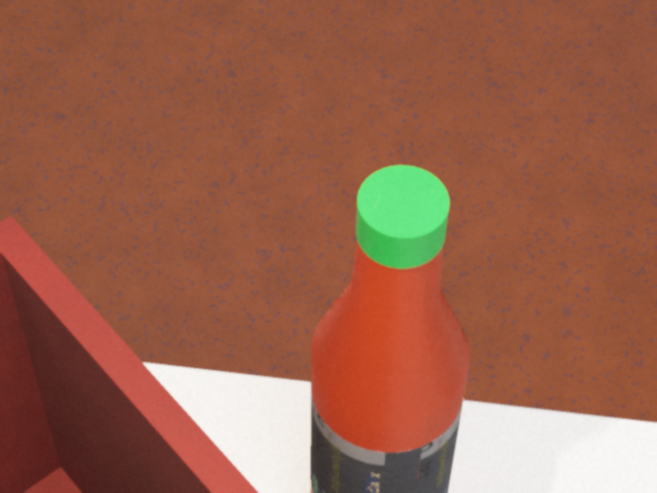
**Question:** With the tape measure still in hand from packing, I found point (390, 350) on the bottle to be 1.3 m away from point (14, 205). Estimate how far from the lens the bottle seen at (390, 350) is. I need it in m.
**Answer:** 0.48

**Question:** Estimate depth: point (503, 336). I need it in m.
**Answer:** 1.625

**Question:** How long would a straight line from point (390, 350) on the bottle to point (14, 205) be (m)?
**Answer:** 1.3

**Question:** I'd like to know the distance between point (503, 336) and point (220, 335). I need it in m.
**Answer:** 0.305

